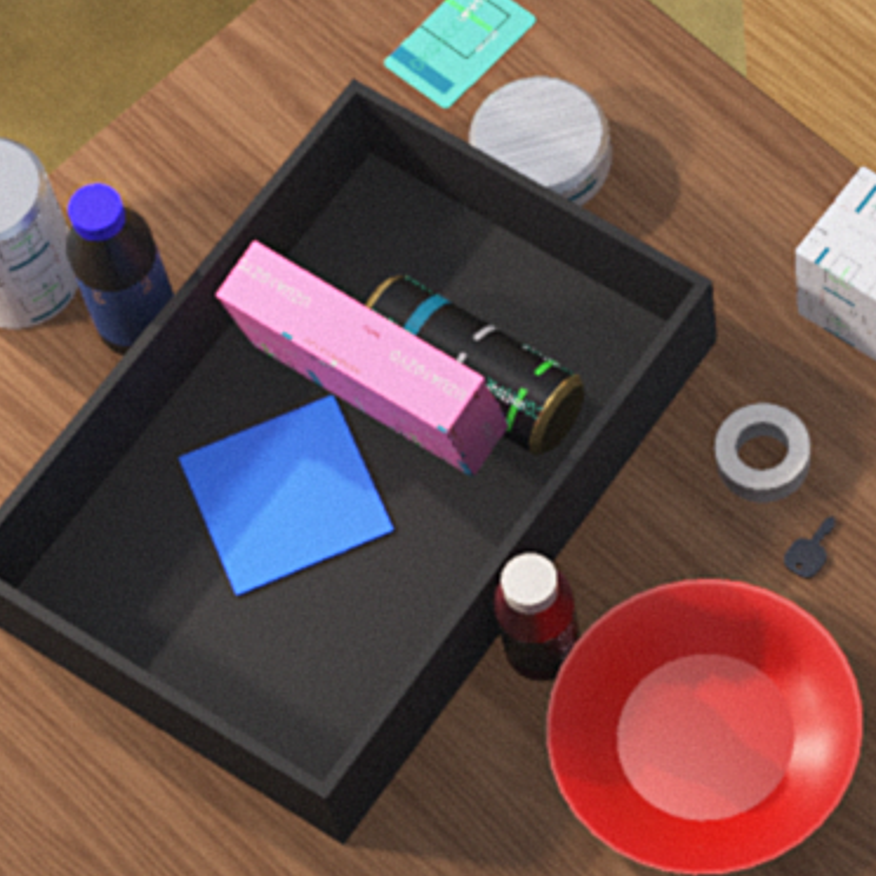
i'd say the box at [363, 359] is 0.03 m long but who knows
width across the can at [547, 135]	0.09 m
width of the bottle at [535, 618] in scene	0.04 m
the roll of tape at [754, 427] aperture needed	0.05 m
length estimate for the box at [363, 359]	0.18 m
